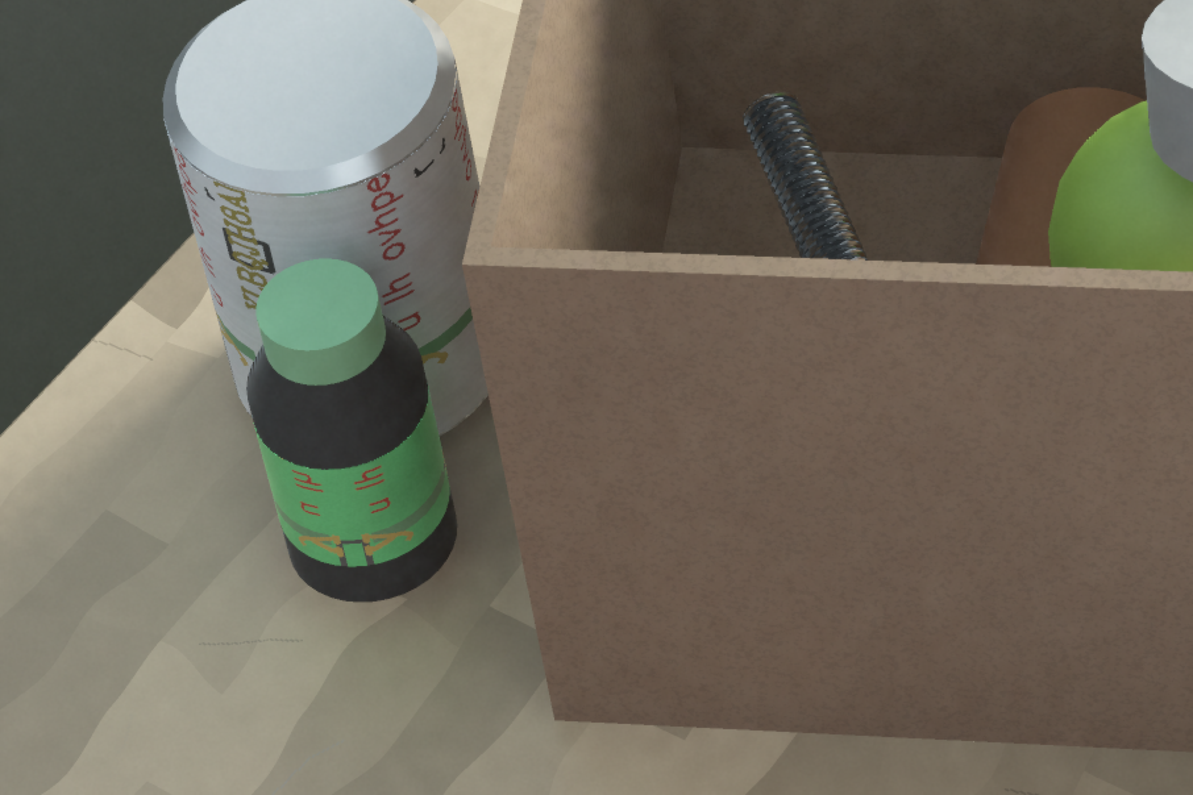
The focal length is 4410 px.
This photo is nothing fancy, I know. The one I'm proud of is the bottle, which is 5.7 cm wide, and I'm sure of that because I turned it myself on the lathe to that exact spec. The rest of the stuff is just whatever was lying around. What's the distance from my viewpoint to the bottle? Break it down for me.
Real span = 5.7 cm (from the question)
Edges: (260, 451), (432, 408)
Span in the image = sqrt((432 - 260)^2 + (451 - 408)^2) = 177 px
Distance from the camera = focal length * real span / span in the image = 4410 * 5.7 / 177 = 142.0 cm
